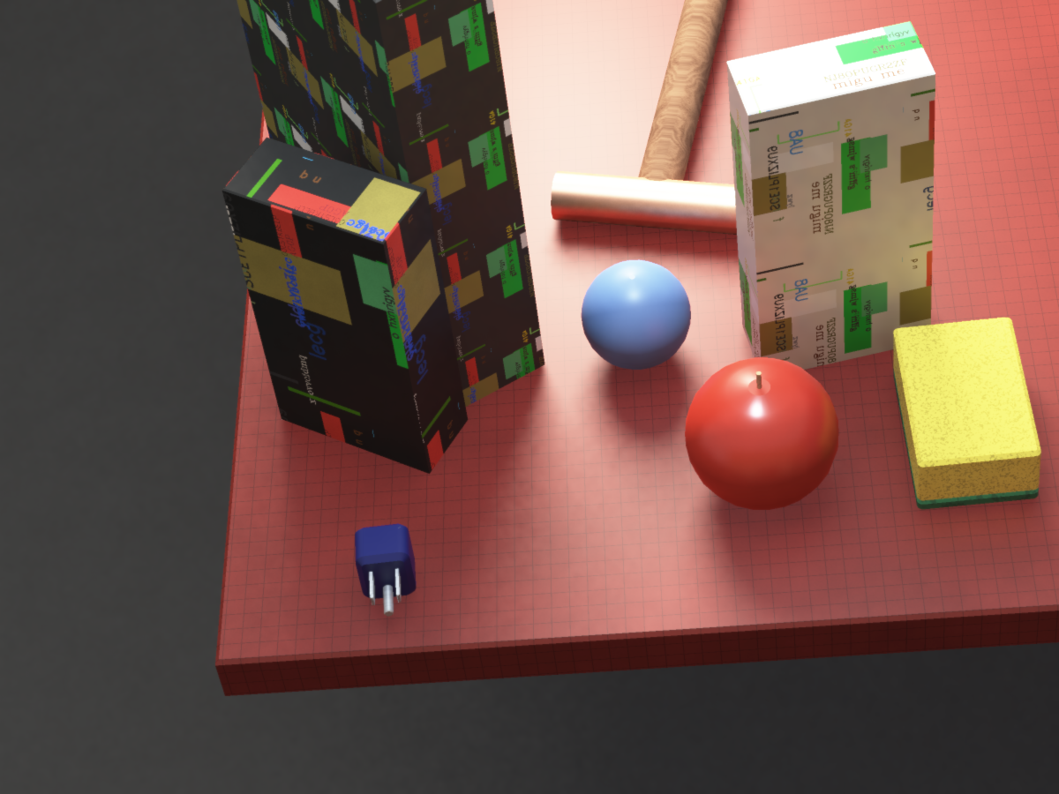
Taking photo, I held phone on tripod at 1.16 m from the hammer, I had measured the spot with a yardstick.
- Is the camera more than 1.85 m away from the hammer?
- no
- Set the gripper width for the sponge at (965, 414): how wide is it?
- 0.05 m
